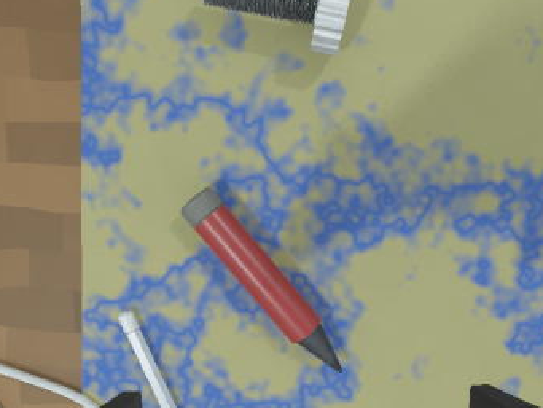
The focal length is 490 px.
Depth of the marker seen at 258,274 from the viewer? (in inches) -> 8.2in
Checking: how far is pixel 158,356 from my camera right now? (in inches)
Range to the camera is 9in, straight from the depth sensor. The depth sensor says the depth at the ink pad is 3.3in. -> 9in
